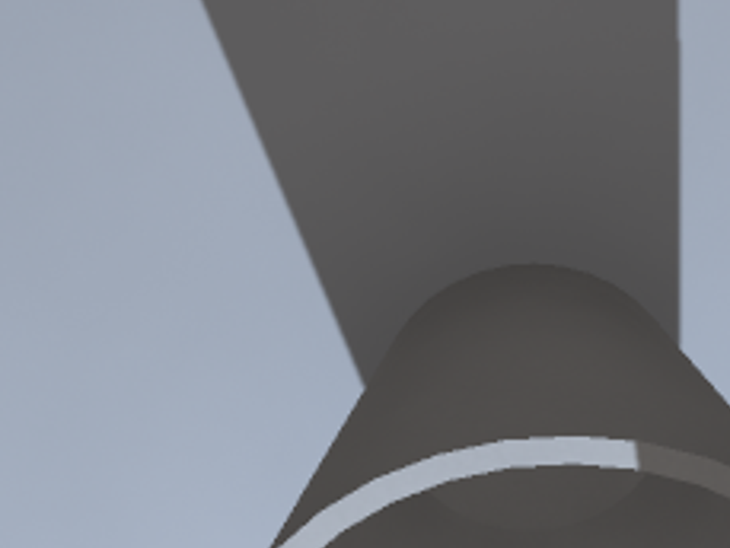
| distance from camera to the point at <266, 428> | 186 mm. |
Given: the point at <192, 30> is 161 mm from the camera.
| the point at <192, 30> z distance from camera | 161 mm. |
